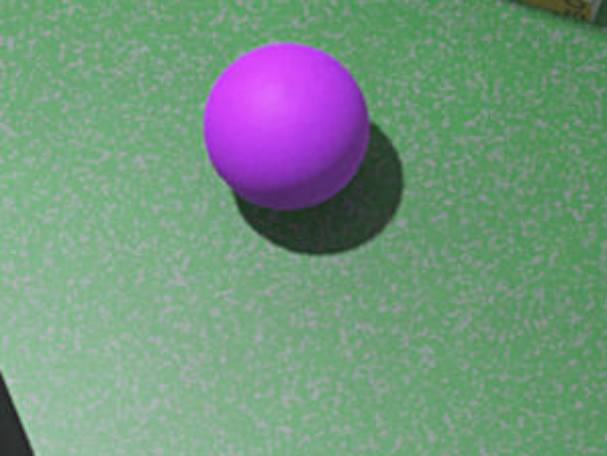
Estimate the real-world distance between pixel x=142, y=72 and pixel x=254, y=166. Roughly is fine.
Around 7 cm.

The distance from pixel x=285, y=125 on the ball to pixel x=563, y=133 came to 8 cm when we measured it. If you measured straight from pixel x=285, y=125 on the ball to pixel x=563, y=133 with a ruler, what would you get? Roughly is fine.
8 cm.

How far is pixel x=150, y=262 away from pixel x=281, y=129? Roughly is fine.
Around 6 cm.

